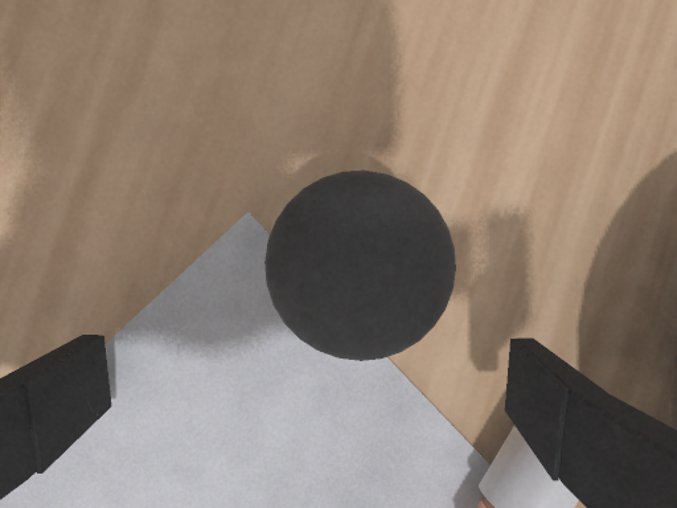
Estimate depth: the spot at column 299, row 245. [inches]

3 in.

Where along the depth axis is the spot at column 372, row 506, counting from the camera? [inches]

4.6 in.

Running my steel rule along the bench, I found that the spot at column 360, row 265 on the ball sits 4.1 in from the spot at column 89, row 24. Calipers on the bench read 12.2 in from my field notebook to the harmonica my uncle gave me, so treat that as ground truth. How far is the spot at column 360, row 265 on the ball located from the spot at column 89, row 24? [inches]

4.1 in.

